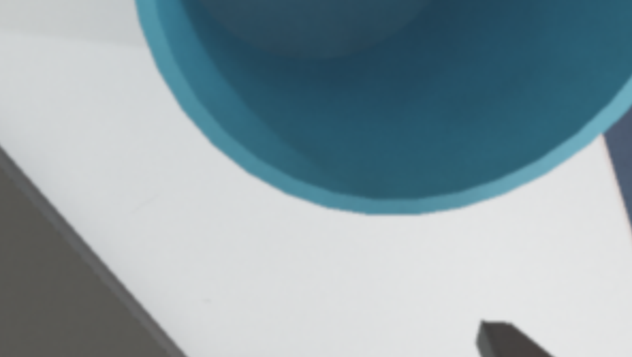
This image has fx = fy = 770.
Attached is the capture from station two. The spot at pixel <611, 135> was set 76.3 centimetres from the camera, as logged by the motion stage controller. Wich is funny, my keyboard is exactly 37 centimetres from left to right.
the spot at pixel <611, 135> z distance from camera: 76.3 centimetres
